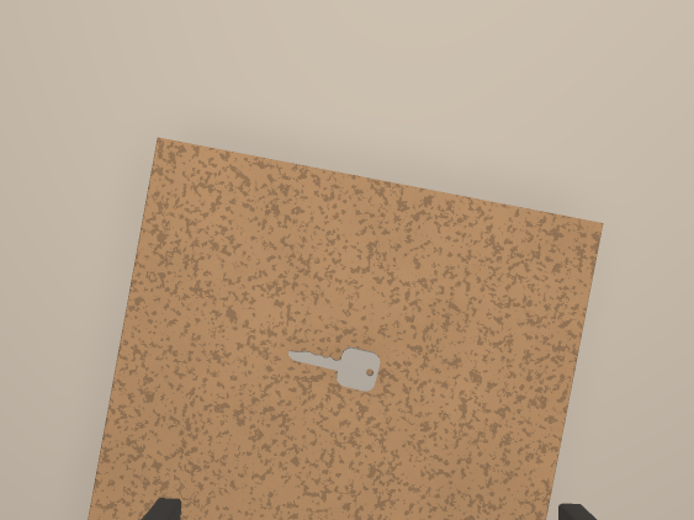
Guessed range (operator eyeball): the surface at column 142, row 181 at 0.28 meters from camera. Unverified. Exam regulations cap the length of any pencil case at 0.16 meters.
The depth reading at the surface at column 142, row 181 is 0.327 meters.
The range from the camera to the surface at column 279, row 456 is 0.29 meters.
